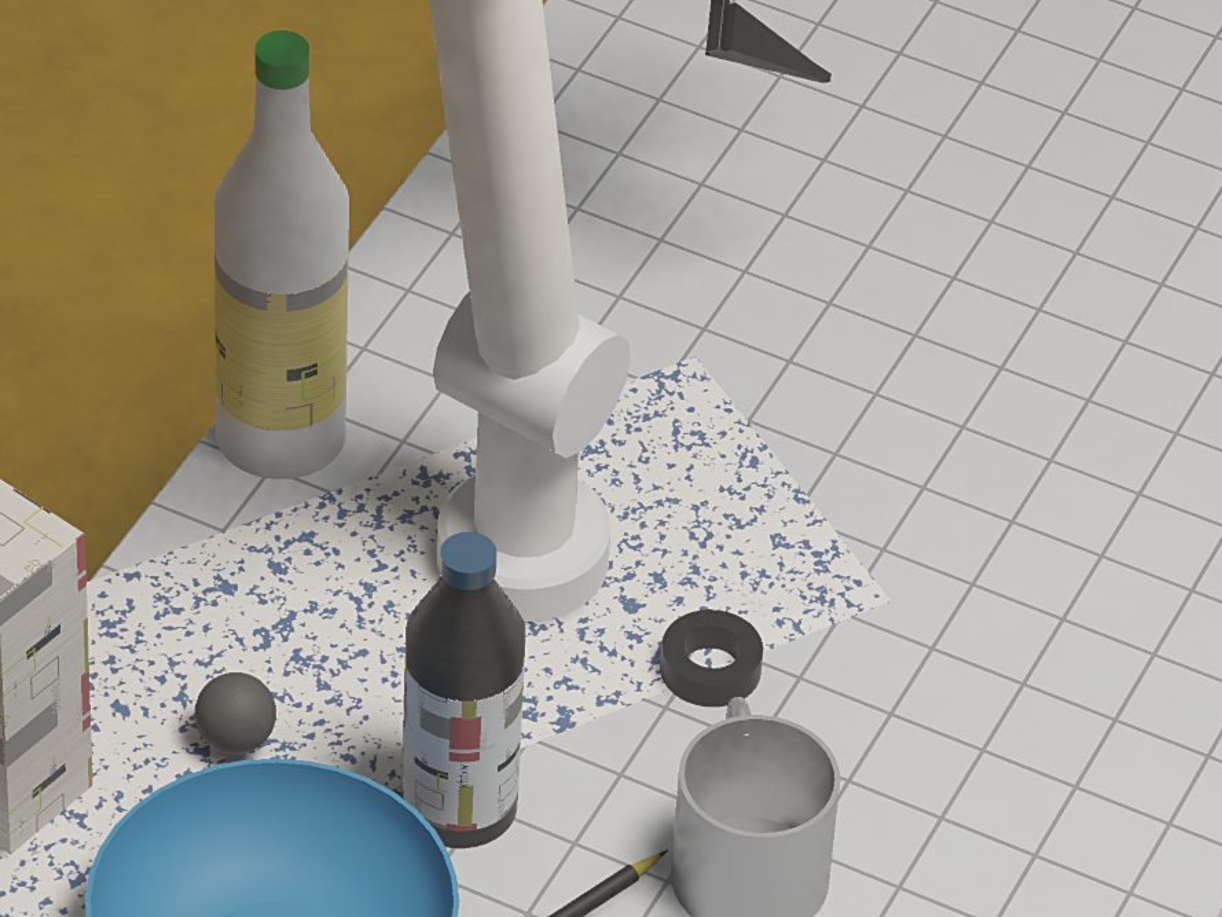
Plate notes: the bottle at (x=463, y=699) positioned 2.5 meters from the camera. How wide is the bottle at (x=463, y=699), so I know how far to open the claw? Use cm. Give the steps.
Depth = 250.0 cm (from the question)
Opposite edges: (404, 687), (522, 692)
Size in pixels = √((522 - 404)² + (692 - 687)²) = 118 px
Focal length ≈ 5760 px
Physical size = depth · size in pixels / focal length = 250.0 · 118 / 5760 = 5.1 cm
